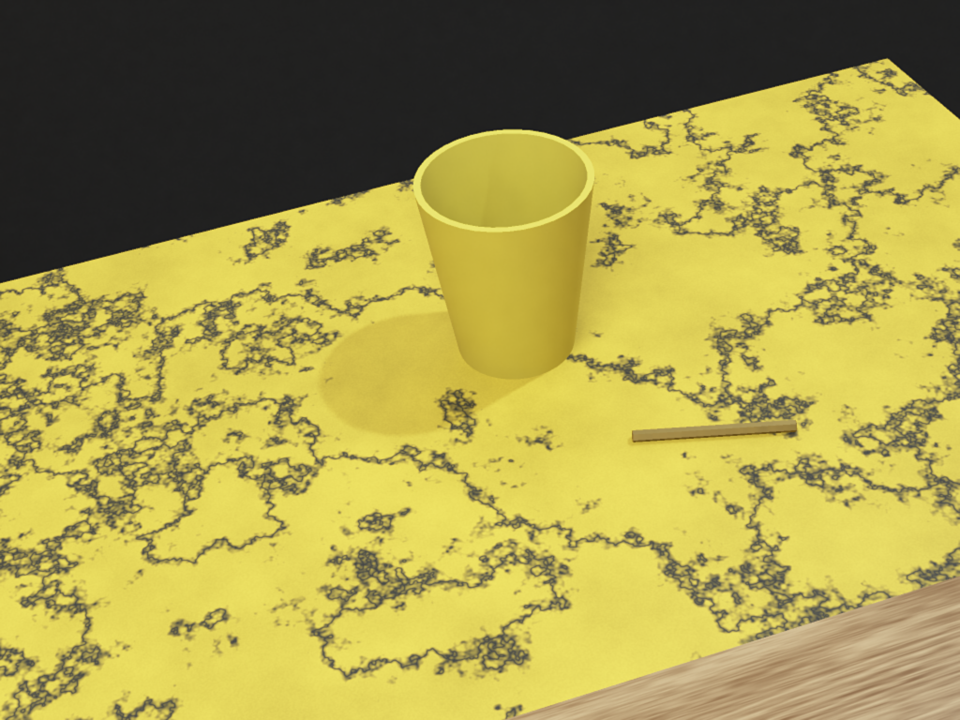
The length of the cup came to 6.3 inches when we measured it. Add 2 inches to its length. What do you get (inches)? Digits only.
8.3
